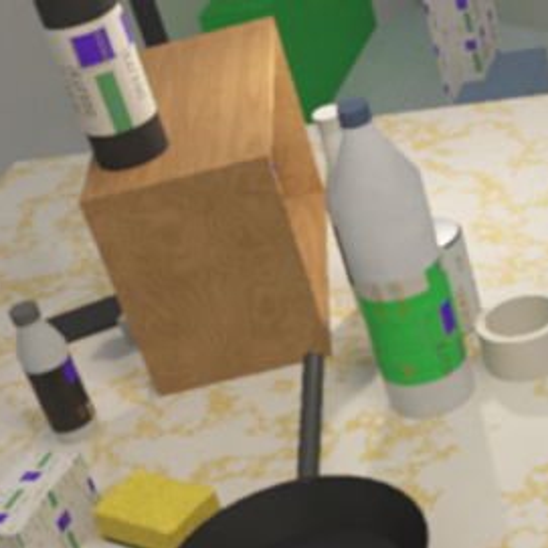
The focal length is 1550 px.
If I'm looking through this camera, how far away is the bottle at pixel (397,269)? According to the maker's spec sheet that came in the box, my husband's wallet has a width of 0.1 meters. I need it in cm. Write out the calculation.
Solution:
Physical size: about 8.4 cm
Opposite edges: (351, 269), (439, 245)
Size in pixels = sqrt((439 - 351)^2 + (269 - 245)^2) = 91 px
Distance from the camera = focal length * physical size / size in pixels = 1550 * 8.4 / 91 = 143.1 cm
